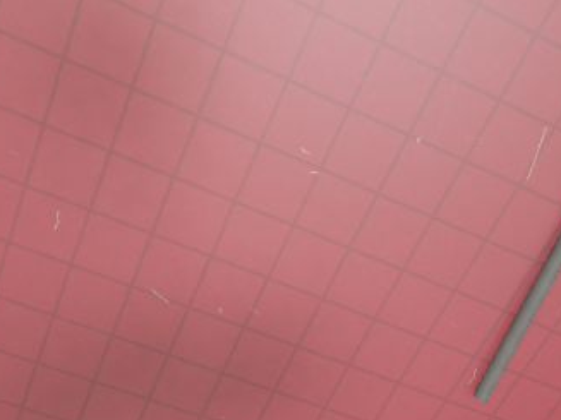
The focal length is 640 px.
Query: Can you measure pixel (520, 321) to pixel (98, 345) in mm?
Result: 143 millimetres
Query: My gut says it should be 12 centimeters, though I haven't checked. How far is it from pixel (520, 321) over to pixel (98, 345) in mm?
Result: 143 millimetres
